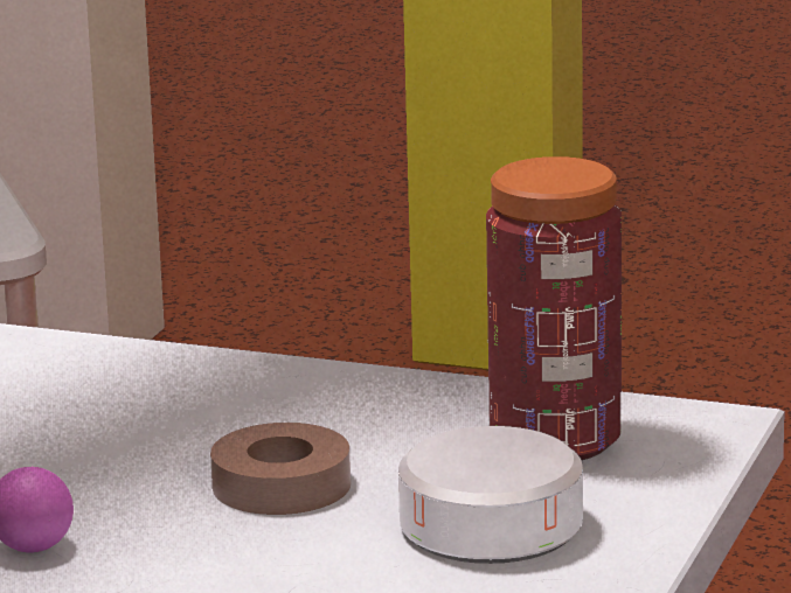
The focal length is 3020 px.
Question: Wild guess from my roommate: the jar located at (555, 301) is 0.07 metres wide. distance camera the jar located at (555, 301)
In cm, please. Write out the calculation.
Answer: Actual size ≈ 6.4 cm
Edge pixels: (487, 308), (620, 308)
Size in pixels = 620 - 487 = 133 px
Distance = focal length × actual size / size in pixels = 3020 × 6.4 / 133 = 145.3 cm
